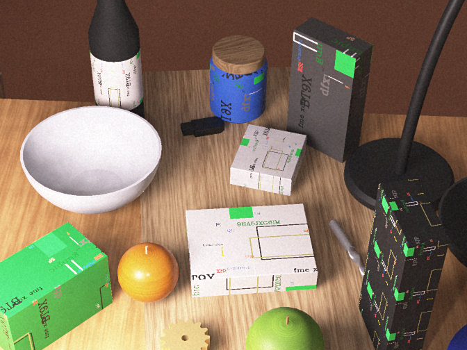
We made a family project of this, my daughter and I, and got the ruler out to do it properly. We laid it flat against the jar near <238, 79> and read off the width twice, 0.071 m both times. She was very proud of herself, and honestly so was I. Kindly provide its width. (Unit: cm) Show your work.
Real span = 7.1 cm, as given
No estimate is needed, so the answer is 7.1 cm.
